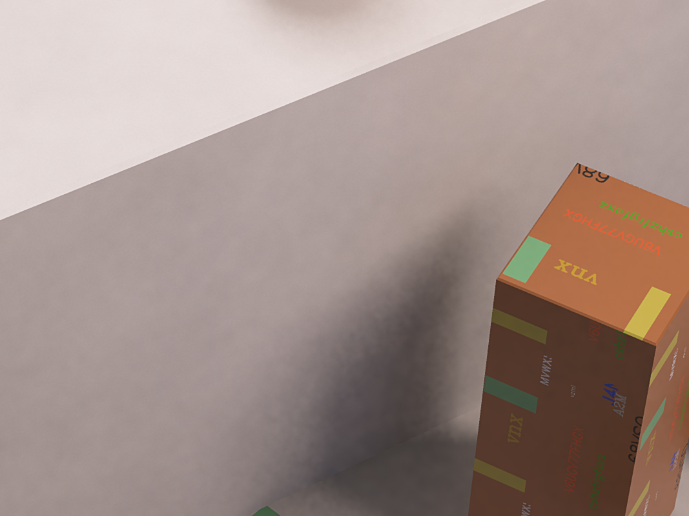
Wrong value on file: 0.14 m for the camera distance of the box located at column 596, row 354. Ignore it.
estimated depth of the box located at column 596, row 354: 1.13 m
